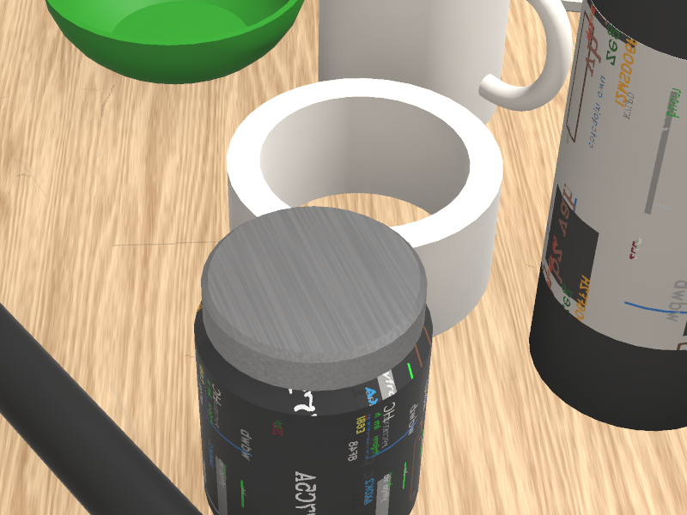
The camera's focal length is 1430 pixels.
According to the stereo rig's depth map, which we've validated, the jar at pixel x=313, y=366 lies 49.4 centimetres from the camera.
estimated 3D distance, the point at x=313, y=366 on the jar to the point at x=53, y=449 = 14.6 centimetres
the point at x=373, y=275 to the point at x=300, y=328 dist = 3.8 centimetres
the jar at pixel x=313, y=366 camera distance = 49.4 centimetres
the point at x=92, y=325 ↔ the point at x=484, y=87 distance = 24.7 centimetres
